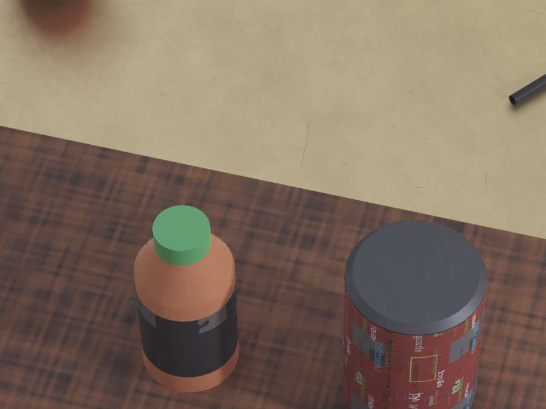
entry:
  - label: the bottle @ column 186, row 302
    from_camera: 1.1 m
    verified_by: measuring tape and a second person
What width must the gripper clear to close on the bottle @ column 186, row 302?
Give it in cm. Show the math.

Depth ~ 110.0 cm (as stated)
Edges: (137, 301), (236, 295)
Size in pixels = sqrt((236 - 137)**2 + (301 - 295)**2) = 99 px
Focal length ~ 2250 px
Actual size = depth * size in pixels / focal length = 110.0 * 99 / 2250 = 4.8 cm
